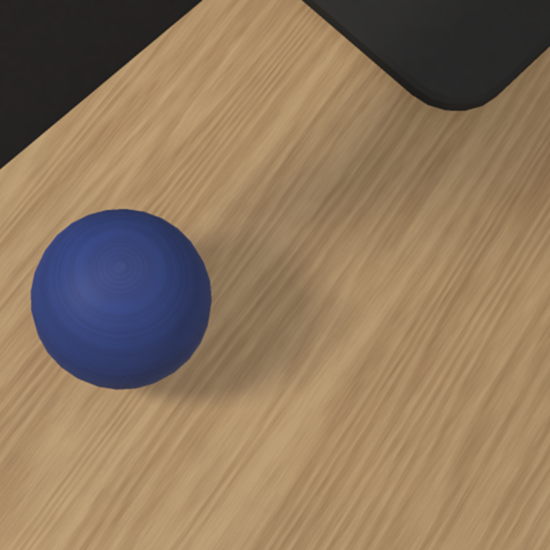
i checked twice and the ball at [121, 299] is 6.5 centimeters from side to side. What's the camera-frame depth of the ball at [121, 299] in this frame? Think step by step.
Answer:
Real size = 6.5 cm (given)
Opposite edges: (41, 342), (199, 256)
Size in the image = √((199 - 41)² + (342 - 256)²) = 180 px
Focal length ≈ 1220 px
Distance from the camera = focal length · real size / size in the image = 1220 · 6.5 / 180 = 44.1 cm
